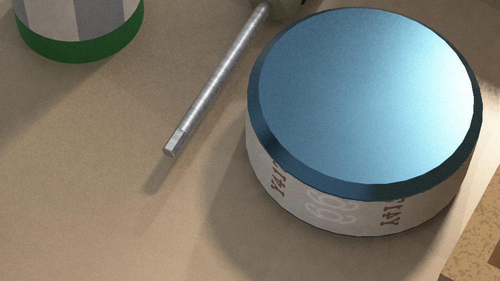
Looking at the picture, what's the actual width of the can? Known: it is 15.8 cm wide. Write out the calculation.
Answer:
Real size = 15.8 cm (from the question)
No estimate is needed, so the answer is 15.8 cm.
